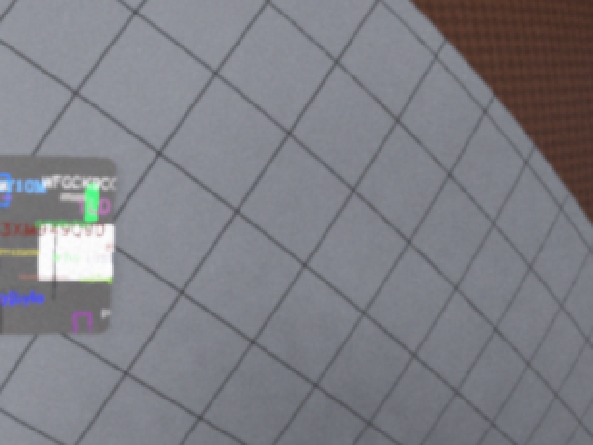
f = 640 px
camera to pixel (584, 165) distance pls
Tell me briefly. Approximately 121.1 cm.
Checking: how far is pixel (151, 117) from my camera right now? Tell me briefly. I'd estimate 19.1 cm.
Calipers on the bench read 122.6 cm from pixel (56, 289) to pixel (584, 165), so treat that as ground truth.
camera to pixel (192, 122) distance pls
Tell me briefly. The camera is 19.7 cm from pixel (192, 122).
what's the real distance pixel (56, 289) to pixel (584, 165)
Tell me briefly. It comes to 122.6 cm.
